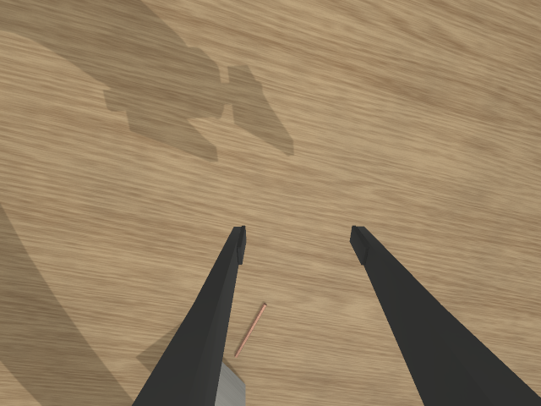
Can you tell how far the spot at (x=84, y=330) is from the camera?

I'd estimate 16.3 cm.

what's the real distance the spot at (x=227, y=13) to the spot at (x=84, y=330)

I'd say 22.3 cm.

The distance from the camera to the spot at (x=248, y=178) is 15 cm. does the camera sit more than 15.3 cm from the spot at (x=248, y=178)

No.

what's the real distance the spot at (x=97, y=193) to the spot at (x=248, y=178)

I get 9.1 cm.

